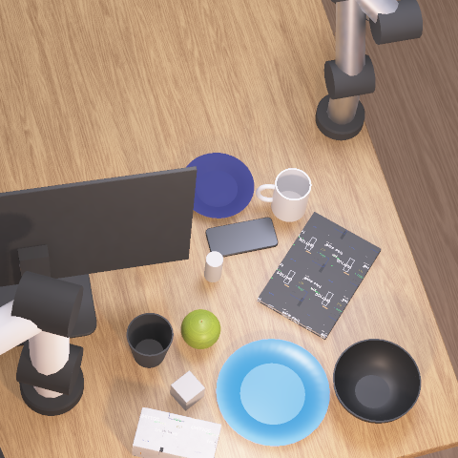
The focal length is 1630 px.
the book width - 0.5 feet
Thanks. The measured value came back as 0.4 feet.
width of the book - 0.4 feet
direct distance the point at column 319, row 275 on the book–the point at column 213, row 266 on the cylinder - 0.6 feet
